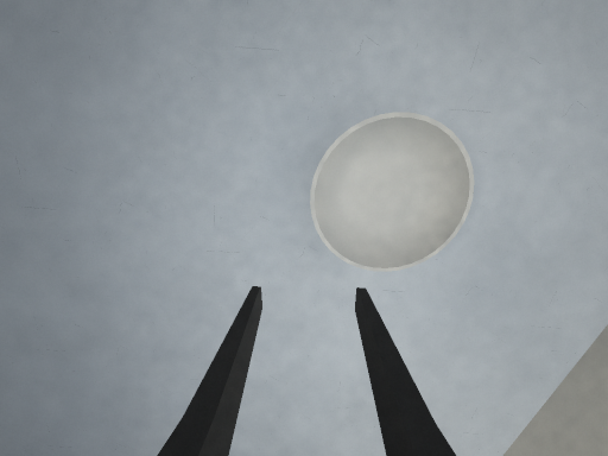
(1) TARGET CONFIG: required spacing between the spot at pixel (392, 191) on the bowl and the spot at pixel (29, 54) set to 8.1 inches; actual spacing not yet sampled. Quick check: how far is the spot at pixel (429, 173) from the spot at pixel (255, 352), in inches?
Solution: 9.2
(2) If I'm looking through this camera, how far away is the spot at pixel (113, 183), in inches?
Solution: 8.4
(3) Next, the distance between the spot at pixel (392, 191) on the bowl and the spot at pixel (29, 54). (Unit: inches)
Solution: 11
